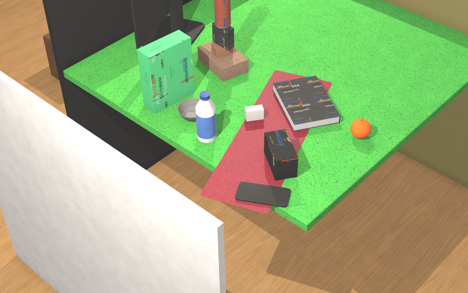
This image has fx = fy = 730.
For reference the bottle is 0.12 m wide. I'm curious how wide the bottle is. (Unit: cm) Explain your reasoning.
True size = 12.0 cm (your figure)
So the width is 12.0 cm.
